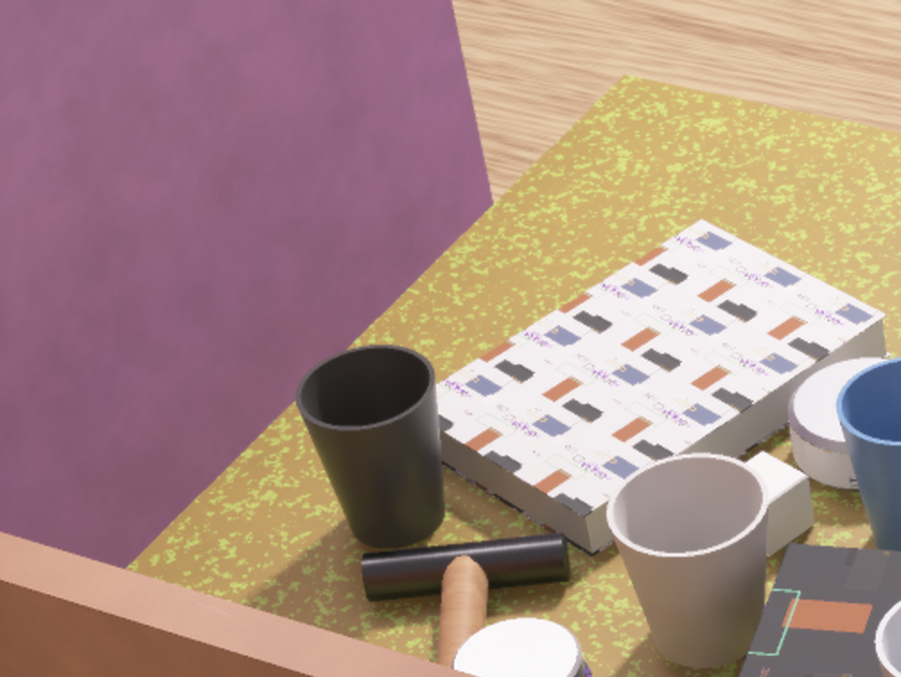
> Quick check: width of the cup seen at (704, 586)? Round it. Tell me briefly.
7 centimetres, roughly.
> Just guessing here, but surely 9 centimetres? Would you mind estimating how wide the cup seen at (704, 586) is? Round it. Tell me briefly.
It's about 7 centimetres across.
